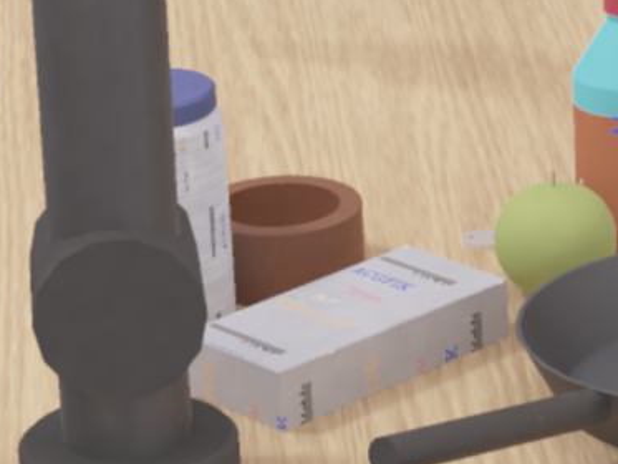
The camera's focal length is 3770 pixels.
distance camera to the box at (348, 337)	2.2m
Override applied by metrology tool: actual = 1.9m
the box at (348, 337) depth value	1.9m
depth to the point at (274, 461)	1.8m
